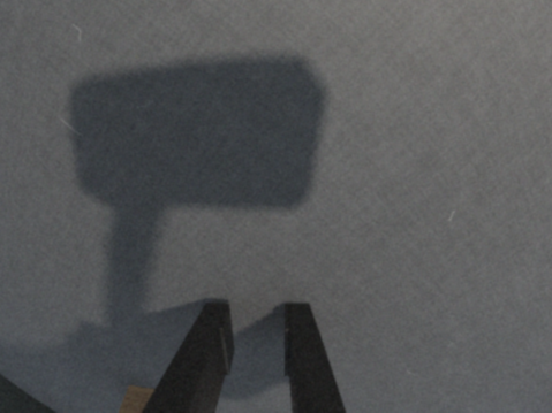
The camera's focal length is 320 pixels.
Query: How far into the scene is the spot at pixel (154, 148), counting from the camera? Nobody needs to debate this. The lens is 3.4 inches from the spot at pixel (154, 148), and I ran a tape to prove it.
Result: 3.4 inches
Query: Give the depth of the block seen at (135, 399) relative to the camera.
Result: approx. 7.4 inches
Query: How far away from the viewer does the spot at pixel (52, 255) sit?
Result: approx. 4.8 inches
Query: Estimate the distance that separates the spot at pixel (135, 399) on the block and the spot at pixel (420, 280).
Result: approx. 8.4 inches
